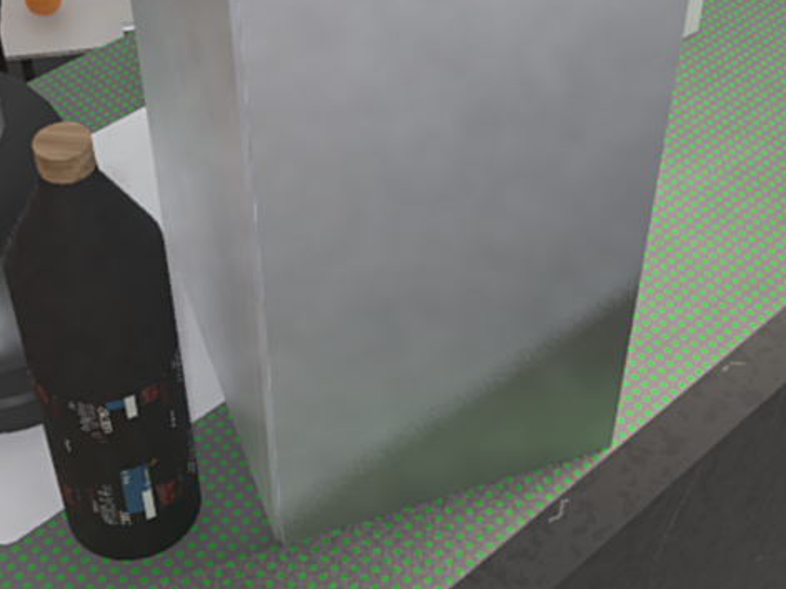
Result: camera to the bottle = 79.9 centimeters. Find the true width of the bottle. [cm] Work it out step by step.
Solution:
Distance from the camera ≈ 79.9 cm (given)
Edges: (27, 359), (175, 322)
Apparent size = √((175 - 27)² + (359 - 322)²) = 153 px
Focal length ≈ 1420 px
Actual size = distance from the camera × apparent size / focal length = 79.9 × 153 / 1420 = 8.6 cm
